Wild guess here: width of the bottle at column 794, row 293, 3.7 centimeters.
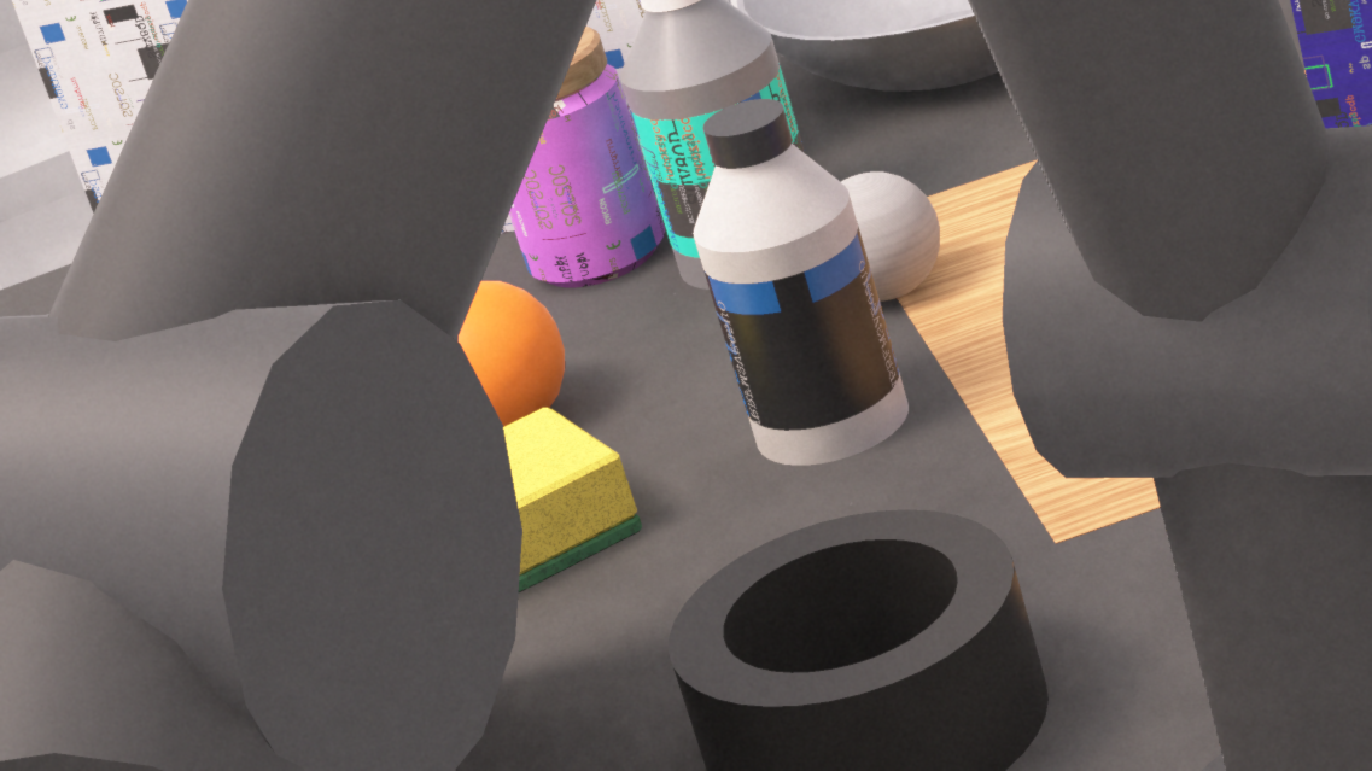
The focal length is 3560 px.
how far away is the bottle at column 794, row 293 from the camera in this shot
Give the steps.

Real size ≈ 5.7 cm
Opposite edges: (714, 303), (866, 258)
Apparent size = √((866 - 714)² + (303 - 258)²) = 159 px
Distance = focal length × real size / apparent size = 3560 × 5.7 / 159 = 127.6 cm
